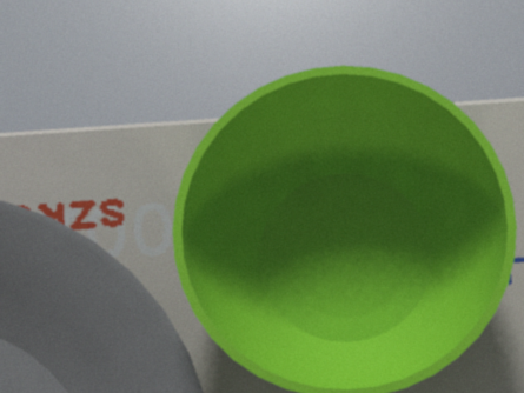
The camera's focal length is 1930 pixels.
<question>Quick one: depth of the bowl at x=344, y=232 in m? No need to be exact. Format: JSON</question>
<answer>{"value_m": 0.66}</answer>
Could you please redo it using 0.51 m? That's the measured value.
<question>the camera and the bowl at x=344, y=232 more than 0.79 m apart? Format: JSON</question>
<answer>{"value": false}</answer>
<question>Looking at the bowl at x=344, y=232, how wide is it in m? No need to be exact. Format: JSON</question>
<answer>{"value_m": 0.08}</answer>
